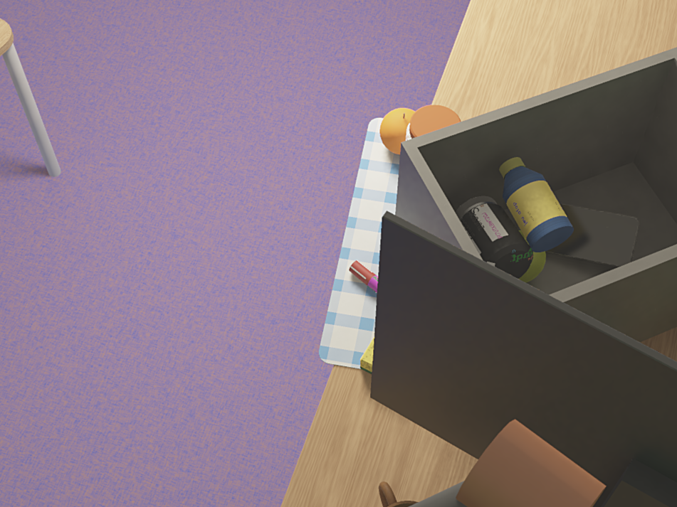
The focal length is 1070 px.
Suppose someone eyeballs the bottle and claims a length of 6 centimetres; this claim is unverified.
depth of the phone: 140 centimetres.
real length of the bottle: 12 centimetres.
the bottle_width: 5 centimetres.
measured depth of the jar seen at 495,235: 128 centimetres.
